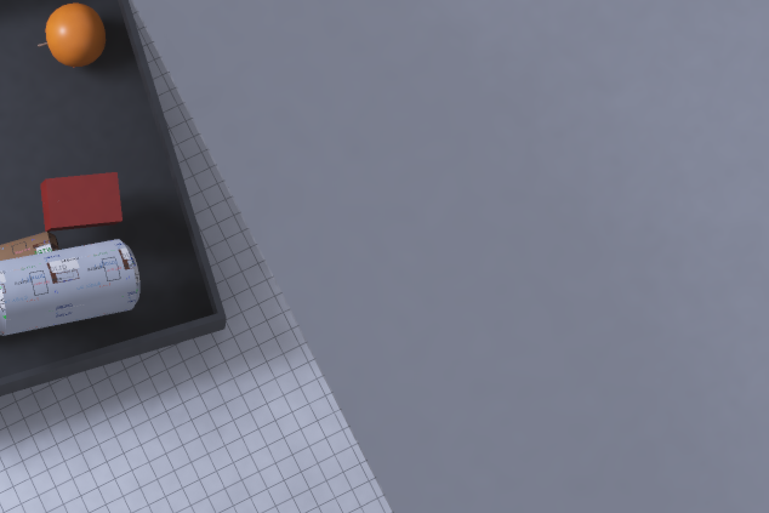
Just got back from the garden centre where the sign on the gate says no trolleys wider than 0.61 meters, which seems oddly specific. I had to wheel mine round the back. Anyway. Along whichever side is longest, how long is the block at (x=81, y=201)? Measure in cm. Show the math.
Depth: about 145.0 cm
Endpoints: (42, 205), (119, 197)
Apparent size = sqrt((119 - 42)^2 + (205 - 197)^2) = 77 px
Focal length: about 1550 px
True size = depth * apparent size / focal length = 145.0 * 77 / 1550 = 7.2 cm
